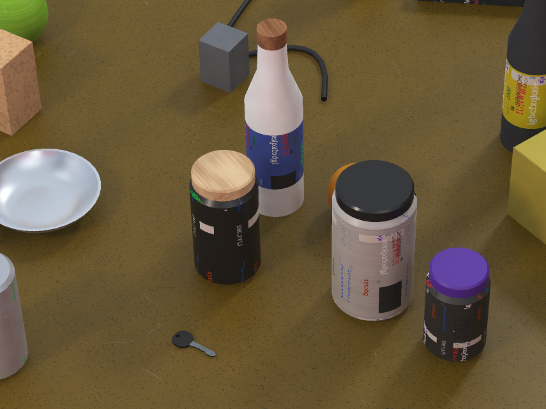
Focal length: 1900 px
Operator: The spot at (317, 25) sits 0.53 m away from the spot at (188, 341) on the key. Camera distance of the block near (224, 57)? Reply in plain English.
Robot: 2.15 m.
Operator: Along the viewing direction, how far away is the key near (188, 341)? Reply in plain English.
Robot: It's 1.89 m away.
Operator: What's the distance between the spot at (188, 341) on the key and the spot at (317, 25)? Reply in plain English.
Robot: It comes to 0.53 m.
